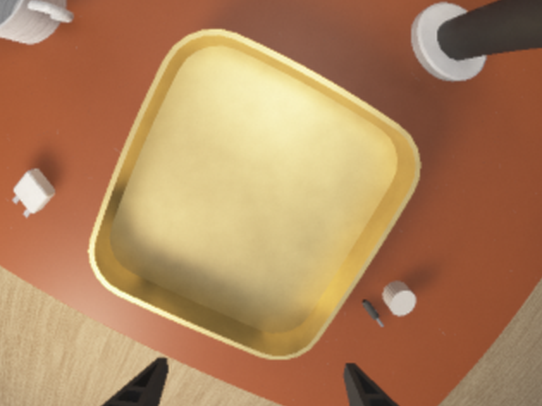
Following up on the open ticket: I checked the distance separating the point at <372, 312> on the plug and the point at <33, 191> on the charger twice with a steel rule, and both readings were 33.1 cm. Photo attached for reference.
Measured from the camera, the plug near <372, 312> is 32.5 cm away.
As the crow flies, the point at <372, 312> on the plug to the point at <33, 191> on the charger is 33.1 cm.
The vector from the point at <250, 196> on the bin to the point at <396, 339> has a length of 21.1 cm.
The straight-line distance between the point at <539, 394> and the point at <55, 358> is 194.2 cm.
